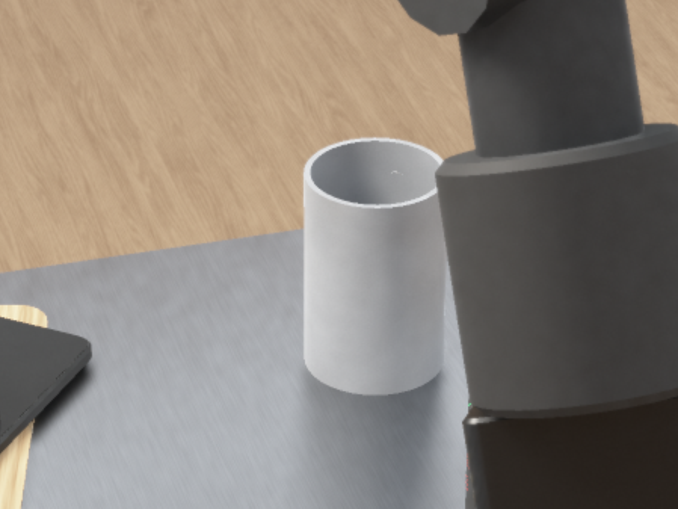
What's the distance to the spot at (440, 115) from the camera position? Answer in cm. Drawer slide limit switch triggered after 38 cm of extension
353.5
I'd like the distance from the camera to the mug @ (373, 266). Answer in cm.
156.1
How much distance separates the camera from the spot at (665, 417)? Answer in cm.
91.4
